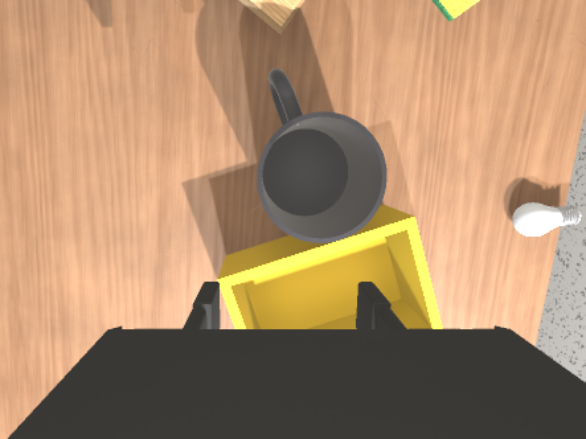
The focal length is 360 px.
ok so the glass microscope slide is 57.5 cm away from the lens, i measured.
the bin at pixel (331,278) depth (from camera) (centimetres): 32
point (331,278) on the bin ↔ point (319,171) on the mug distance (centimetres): 9.5
